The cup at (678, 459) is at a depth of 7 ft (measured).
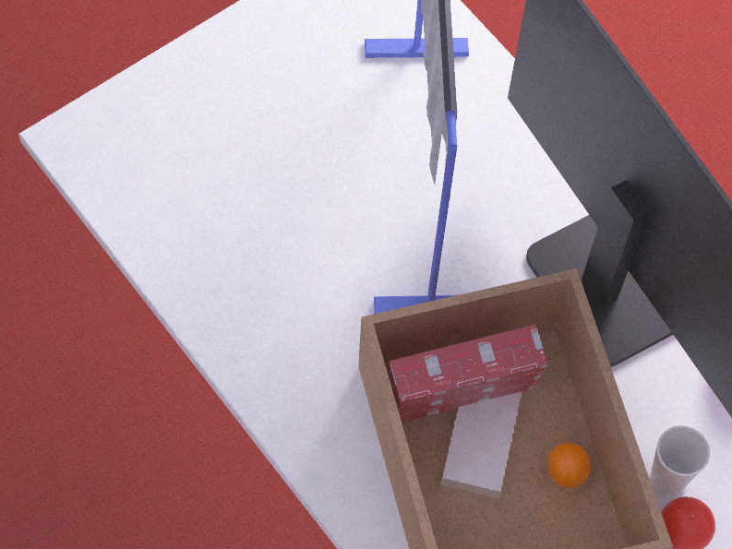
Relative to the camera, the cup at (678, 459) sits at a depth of 7 ft.
